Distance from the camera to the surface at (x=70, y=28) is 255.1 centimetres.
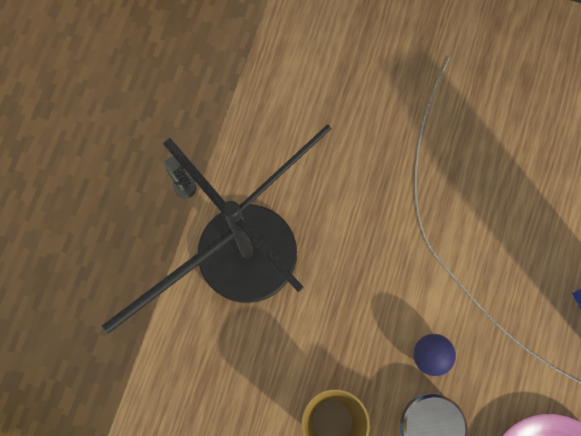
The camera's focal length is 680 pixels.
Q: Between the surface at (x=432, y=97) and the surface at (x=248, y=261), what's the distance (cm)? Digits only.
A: 48.2
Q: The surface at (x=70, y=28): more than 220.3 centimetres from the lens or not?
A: Yes.
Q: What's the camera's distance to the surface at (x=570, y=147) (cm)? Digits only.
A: 131.6
